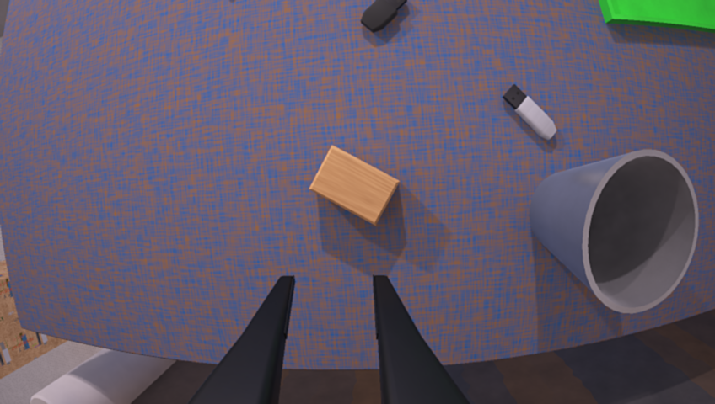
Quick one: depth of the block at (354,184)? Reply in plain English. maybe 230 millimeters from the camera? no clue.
The block at (354,184) is at a depth of 212 millimeters.

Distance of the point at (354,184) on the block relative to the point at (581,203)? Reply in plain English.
Taking depth into account, the point at (354,184) on the block and the point at (581,203) are 123 millimeters apart.

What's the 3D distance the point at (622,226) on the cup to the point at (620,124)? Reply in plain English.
Measured point to point, the point at (622,226) on the cup and the point at (620,124) are 81 millimeters apart.

